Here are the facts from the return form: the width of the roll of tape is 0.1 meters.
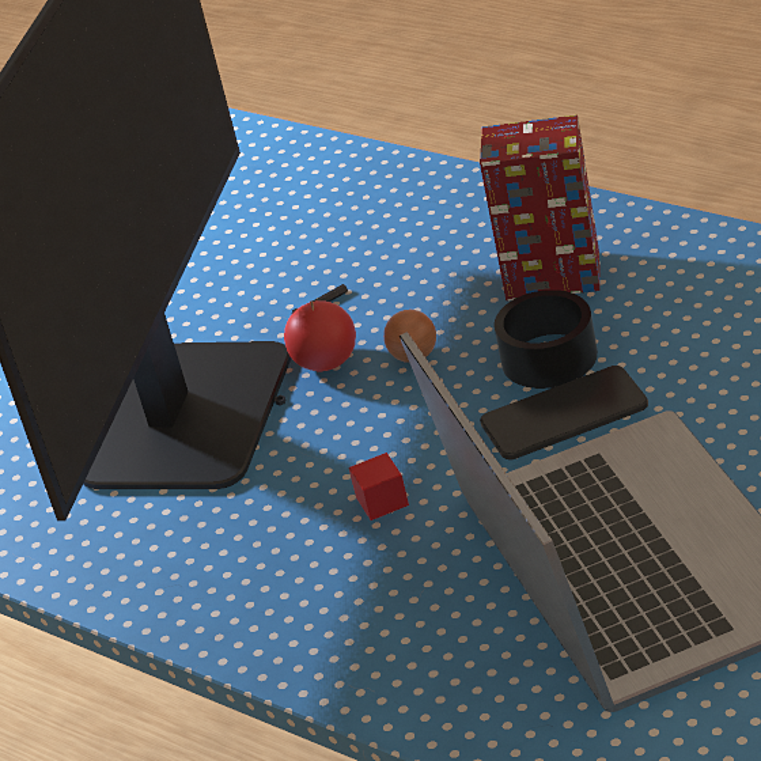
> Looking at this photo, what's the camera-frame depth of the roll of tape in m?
That's 2.36 meters.
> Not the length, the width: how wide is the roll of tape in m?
It's 0.1 meters, as stated.
